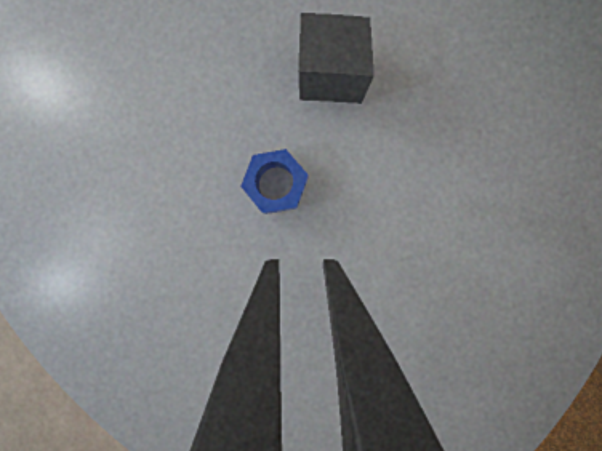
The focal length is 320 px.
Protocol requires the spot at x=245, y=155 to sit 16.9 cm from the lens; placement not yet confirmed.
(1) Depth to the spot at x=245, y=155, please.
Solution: It's 18.7 cm away.
